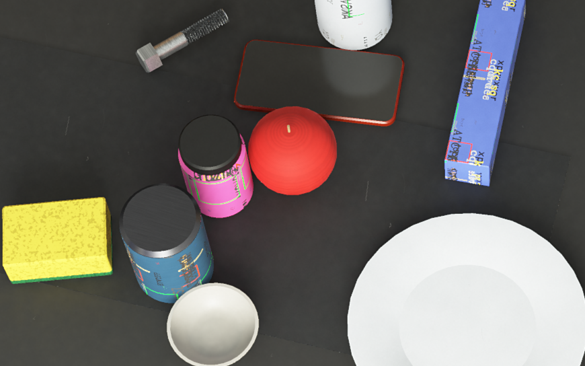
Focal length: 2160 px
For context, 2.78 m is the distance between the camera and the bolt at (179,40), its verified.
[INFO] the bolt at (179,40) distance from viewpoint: 2.78 m.
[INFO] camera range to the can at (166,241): 2.52 m.
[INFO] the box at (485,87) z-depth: 2.68 m.
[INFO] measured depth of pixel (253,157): 2.64 m.
